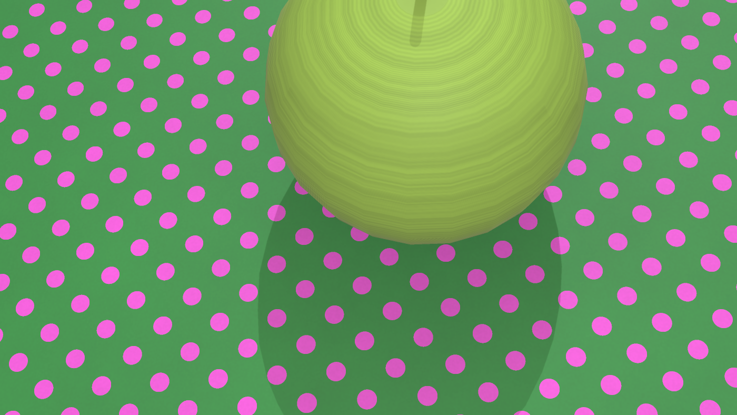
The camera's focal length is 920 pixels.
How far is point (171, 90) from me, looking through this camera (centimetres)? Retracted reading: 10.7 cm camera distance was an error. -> about 28.4 cm
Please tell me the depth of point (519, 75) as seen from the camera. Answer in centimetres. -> about 20 cm
